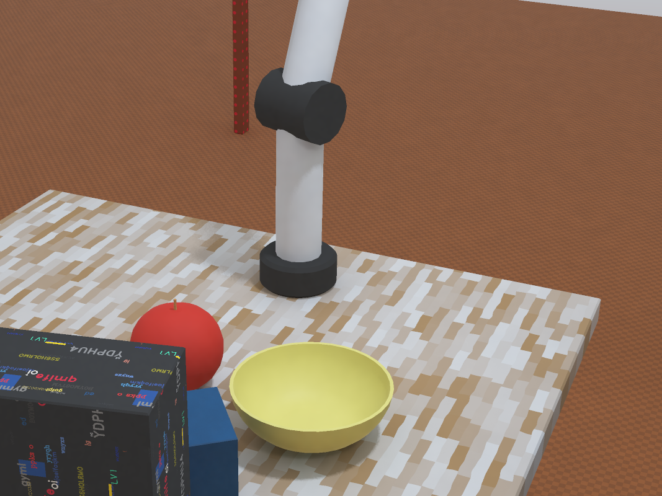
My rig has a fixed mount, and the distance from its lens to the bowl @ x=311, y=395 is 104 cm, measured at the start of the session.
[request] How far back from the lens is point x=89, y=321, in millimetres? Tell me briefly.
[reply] 1163 mm.
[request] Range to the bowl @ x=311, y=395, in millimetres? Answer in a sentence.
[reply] No need to estimate: it's 1040 mm.
